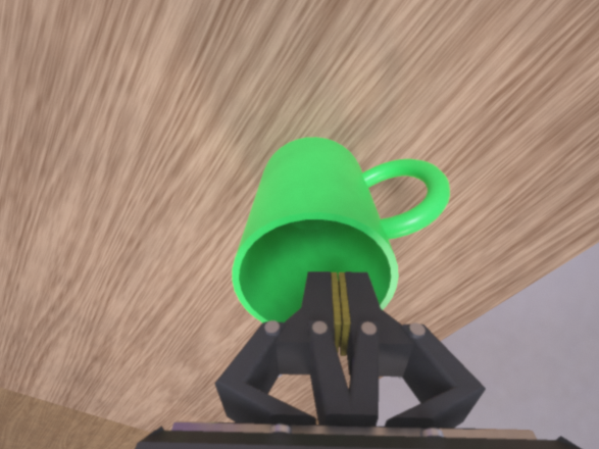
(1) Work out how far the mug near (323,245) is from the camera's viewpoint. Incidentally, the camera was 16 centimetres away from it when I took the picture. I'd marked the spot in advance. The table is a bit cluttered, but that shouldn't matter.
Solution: 16 centimetres
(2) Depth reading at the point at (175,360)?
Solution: 25.3 centimetres
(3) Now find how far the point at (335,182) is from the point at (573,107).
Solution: 12.7 centimetres
